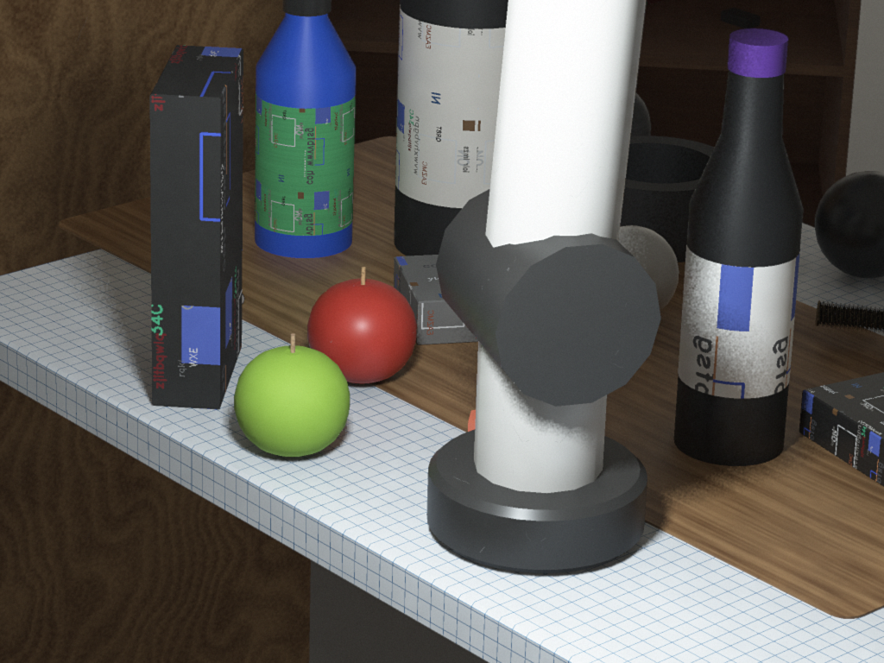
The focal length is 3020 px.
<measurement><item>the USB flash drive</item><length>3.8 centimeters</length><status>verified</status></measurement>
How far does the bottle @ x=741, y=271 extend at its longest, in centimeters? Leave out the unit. 24
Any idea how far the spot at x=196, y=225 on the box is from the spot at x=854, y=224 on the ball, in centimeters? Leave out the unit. 44
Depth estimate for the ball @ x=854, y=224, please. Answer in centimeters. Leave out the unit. 185
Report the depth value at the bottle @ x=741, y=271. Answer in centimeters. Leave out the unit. 158
